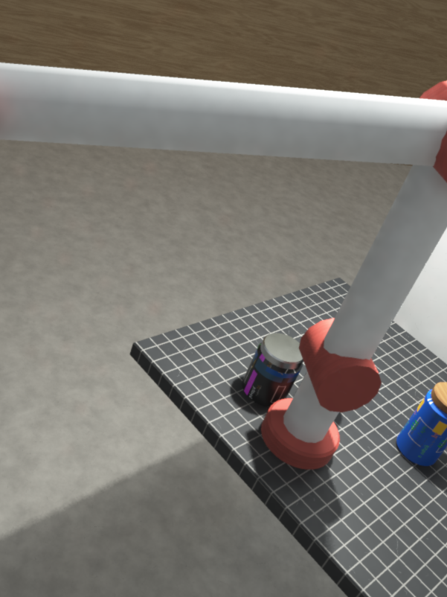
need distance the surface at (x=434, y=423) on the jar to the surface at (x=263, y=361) roughly 279 mm
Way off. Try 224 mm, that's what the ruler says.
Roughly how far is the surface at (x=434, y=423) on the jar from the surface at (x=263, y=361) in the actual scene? Straight line: 224 mm.
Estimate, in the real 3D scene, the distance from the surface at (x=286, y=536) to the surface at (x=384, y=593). Straight line: 1003 mm.
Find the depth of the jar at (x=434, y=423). The depth is 804 mm.
